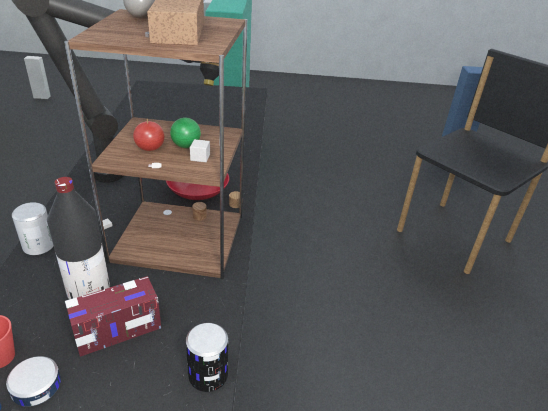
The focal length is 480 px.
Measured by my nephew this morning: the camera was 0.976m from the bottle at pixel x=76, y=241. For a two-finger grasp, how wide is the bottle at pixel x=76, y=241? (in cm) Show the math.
Distance from the camera = 97.6 cm (from the question)
Endpoints: (52, 242), (98, 229)
Apparent size = sqrt((98 - 52)**2 + (242 - 229)**2) = 48 px
Actual size = distance from the camera * apparent size / focal length = 97.6 * 48 / 480 = 9.8 cm
